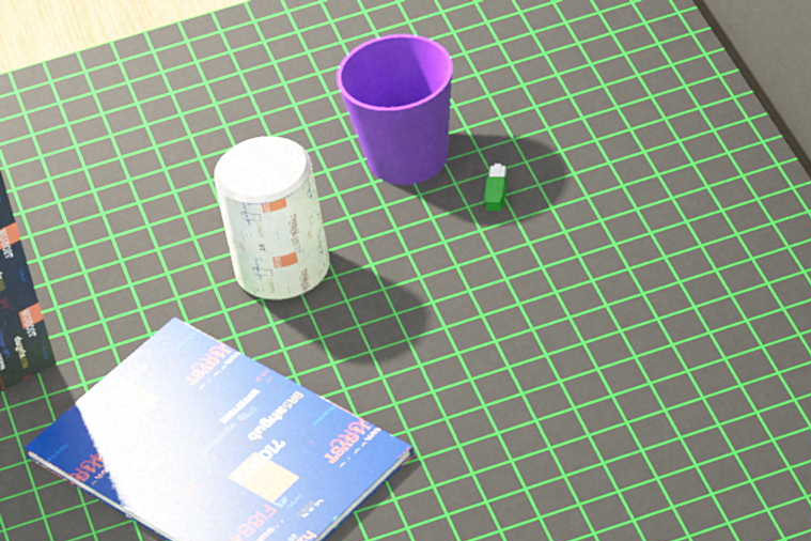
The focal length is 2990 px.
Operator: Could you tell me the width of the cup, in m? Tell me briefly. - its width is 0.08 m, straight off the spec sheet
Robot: Based on your figure, 0.08 m.
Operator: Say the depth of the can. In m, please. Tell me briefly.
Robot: The camera is 2.25 m from the can.
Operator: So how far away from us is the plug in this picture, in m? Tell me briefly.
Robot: 2.37 m.
